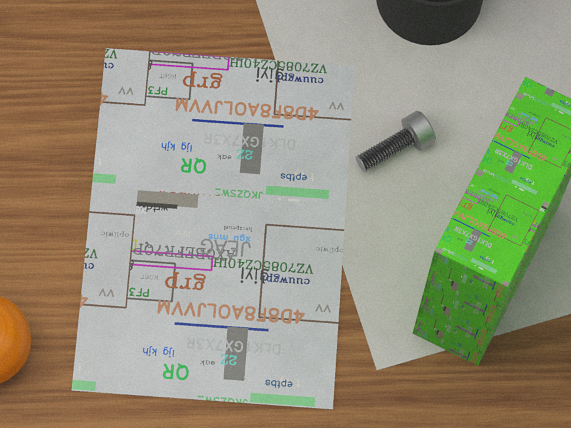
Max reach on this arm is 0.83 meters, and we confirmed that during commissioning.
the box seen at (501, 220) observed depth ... 1.7 meters
